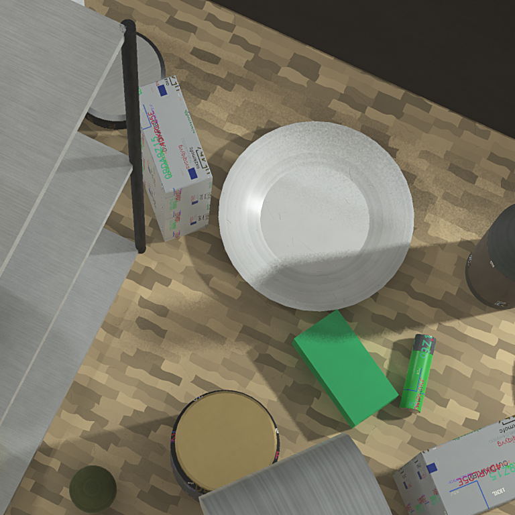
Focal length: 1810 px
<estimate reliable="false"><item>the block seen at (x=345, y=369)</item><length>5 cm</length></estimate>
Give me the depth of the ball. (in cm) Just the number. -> 148
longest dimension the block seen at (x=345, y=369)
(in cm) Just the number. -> 9
